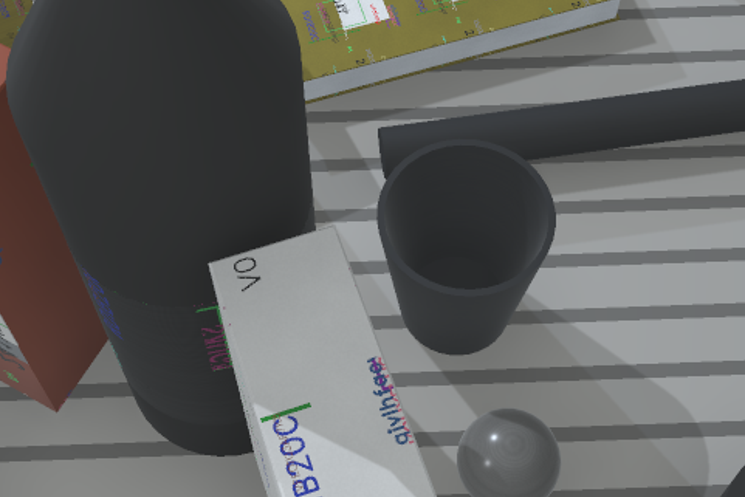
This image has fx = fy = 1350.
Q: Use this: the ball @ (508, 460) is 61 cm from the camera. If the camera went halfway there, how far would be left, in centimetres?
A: 30.5
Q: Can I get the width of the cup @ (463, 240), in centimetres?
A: 7.8
